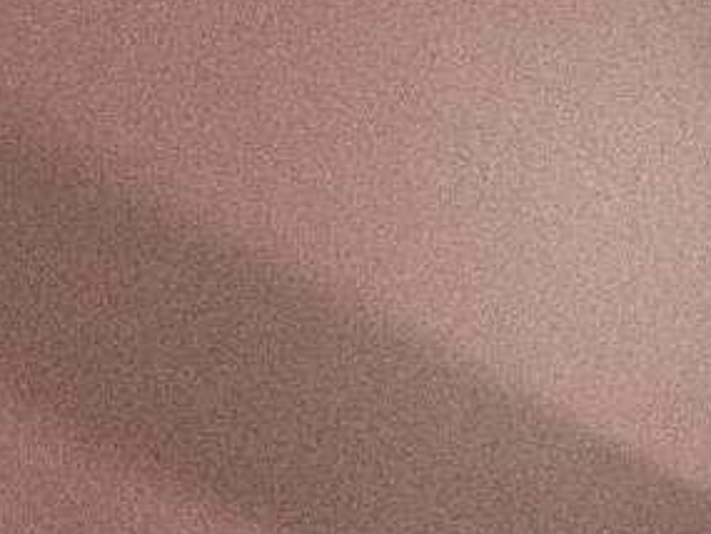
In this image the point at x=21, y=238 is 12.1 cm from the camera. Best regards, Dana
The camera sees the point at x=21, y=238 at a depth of 12.1 cm.
